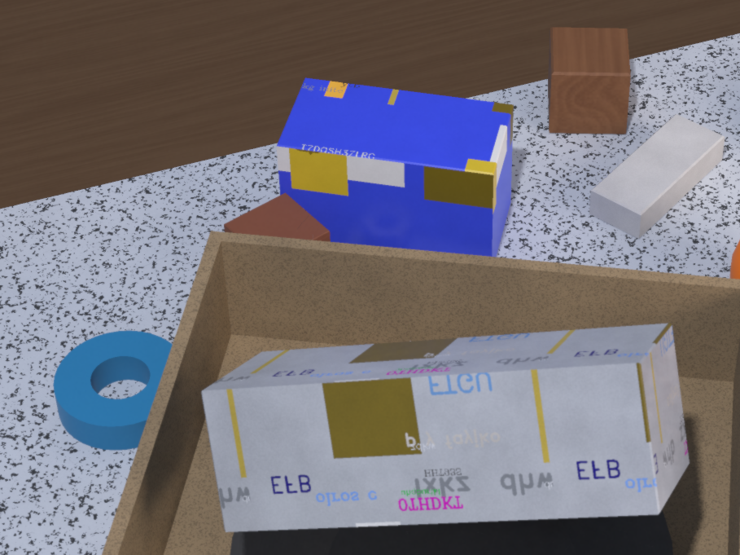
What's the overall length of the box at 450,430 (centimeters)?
21.9

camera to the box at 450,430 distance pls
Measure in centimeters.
85.9

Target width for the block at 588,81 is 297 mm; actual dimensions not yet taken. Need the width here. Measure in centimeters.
5.1

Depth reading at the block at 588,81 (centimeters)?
120.8

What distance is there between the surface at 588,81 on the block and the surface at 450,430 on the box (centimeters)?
40

